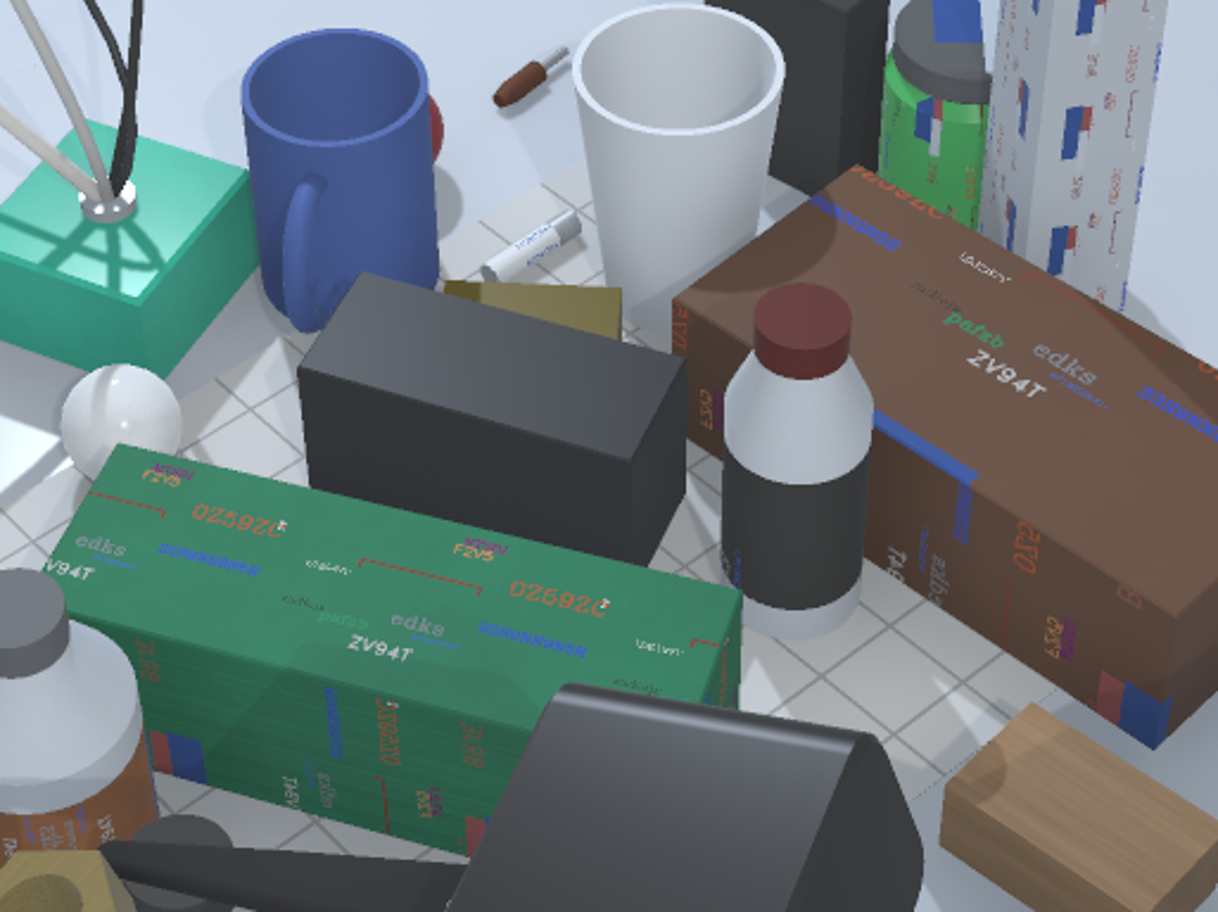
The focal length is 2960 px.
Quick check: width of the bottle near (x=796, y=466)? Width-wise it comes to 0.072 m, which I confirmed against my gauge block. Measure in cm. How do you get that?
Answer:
Physical span = 7.2 cm (from the question)
No estimate is needed, so the answer is 7.2 cm.
